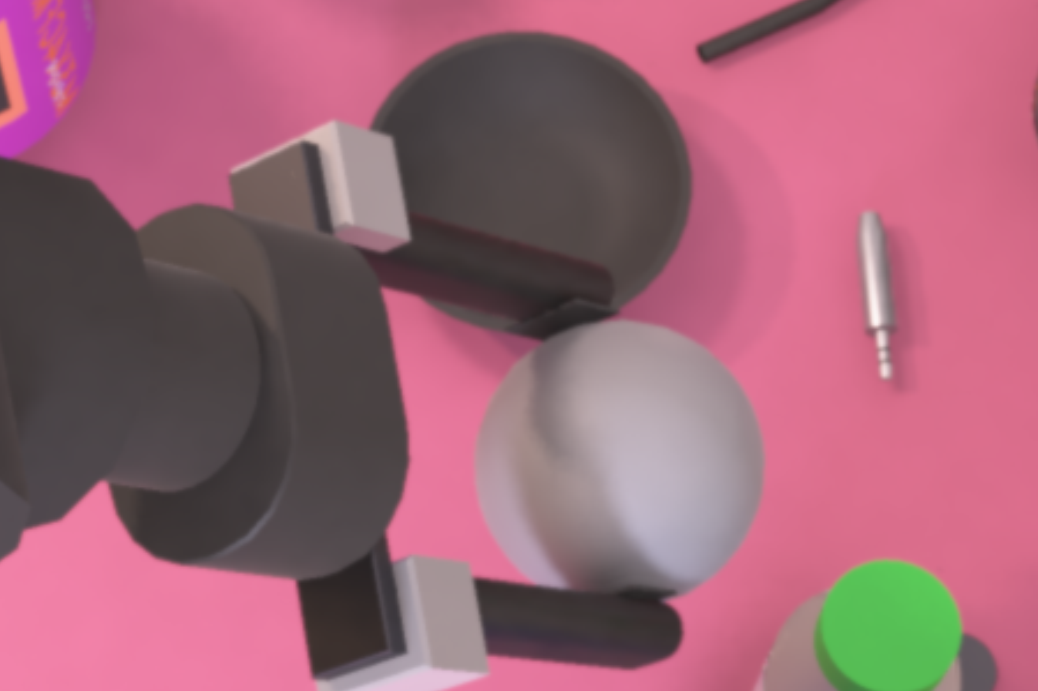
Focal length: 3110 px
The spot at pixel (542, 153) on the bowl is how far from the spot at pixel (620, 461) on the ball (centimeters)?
17.8
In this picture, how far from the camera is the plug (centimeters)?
82.1
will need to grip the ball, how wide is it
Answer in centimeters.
6.5
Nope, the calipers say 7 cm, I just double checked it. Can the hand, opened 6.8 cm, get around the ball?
no
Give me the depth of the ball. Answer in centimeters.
73.3
